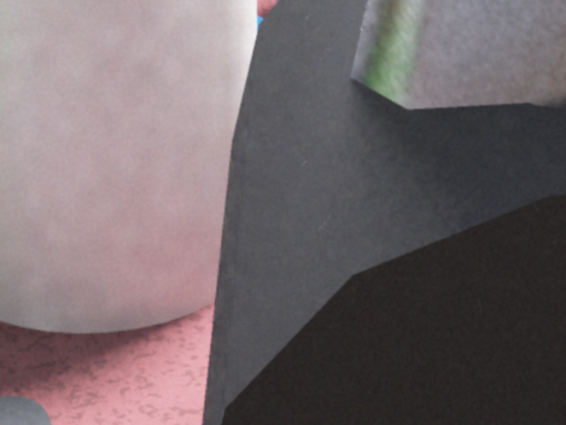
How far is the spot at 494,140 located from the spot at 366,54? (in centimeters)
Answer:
3.6 centimetres
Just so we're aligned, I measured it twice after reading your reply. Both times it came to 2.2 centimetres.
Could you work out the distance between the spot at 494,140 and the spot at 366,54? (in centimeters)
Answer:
2.2 centimetres
